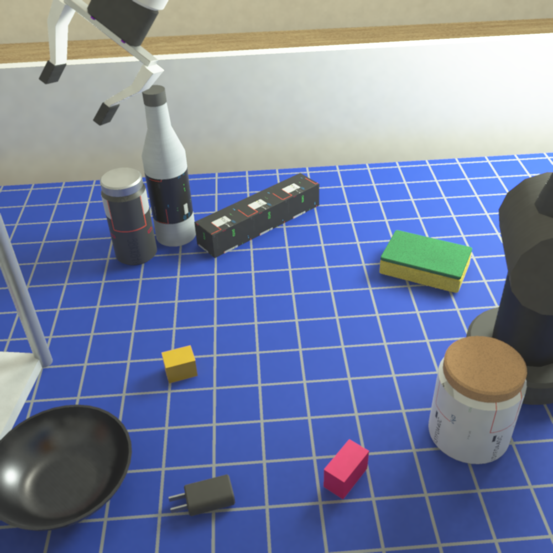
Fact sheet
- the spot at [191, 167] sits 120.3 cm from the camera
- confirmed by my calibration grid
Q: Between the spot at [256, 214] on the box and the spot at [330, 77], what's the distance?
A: Roughly 31 cm.
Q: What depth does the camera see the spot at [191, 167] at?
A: 120.3 cm.
